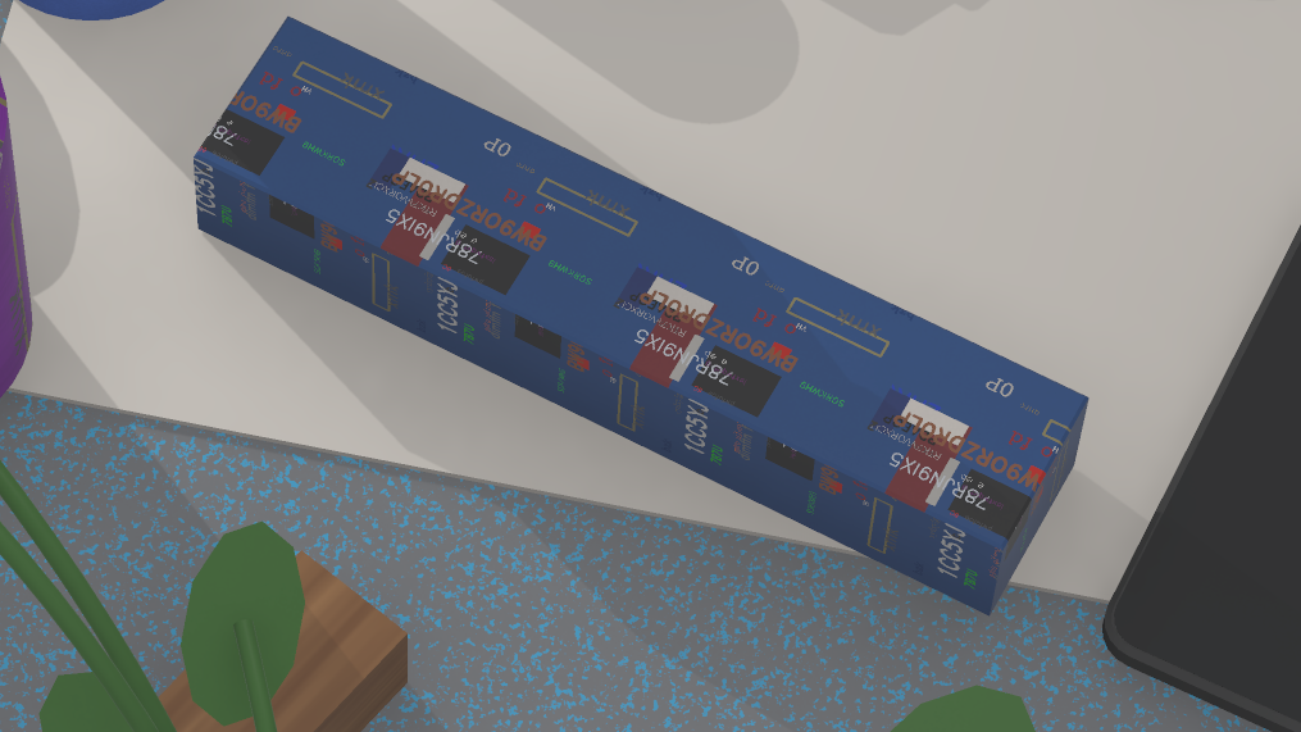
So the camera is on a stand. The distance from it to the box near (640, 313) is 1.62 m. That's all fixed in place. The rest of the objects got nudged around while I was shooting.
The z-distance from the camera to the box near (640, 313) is 1.62 m.
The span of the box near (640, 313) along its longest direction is 0.27 m.
